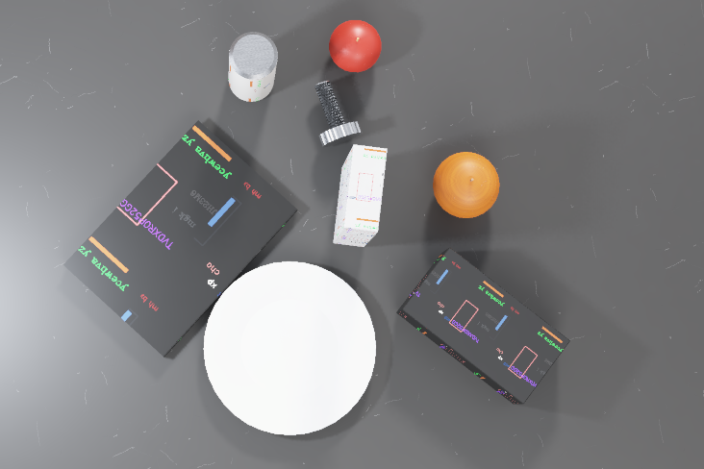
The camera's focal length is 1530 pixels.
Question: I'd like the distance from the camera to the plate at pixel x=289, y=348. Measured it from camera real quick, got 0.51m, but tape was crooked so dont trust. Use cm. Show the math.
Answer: Real size ≈ 19.3 cm
Opposite edges: (228, 287), (350, 409)
Size in pixels = √((350 − 228)² + (409 − 287)²) = 173 px
Depth = focal length × real size ÷ size in pixels = 1530 × 19.3 ÷ 173 = 170.7 cm
